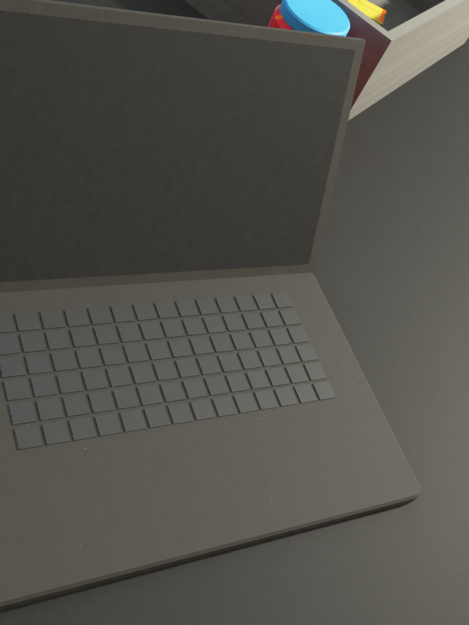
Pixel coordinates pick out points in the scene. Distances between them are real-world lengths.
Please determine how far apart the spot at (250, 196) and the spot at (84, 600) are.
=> Straight line: 34.4 centimetres.
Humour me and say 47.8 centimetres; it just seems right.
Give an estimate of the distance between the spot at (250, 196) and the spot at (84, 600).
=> approx 34.4 centimetres
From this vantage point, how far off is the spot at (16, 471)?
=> It's 49.5 centimetres away.
